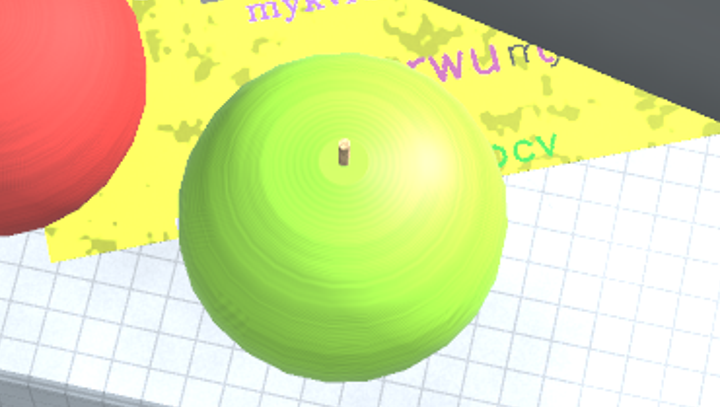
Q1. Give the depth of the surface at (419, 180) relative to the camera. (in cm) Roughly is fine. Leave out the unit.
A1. 61

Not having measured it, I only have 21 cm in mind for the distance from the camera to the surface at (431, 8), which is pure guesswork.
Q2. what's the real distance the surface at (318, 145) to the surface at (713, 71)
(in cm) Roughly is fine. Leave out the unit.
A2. 11

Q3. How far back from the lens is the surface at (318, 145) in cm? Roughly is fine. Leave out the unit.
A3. 61

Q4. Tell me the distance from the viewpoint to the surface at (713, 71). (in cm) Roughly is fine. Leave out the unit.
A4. 67

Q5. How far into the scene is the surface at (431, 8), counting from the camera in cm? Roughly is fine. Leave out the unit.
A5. 70

